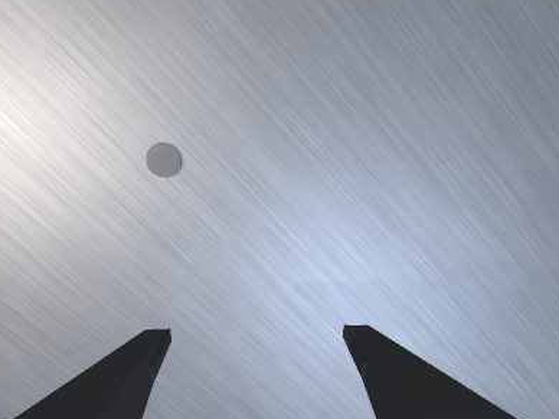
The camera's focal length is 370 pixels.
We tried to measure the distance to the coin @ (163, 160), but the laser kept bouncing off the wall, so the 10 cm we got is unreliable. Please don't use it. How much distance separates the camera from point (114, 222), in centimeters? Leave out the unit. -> 22.2
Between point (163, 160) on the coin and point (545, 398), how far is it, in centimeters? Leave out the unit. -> 32.1
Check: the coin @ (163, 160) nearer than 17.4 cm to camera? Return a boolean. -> false
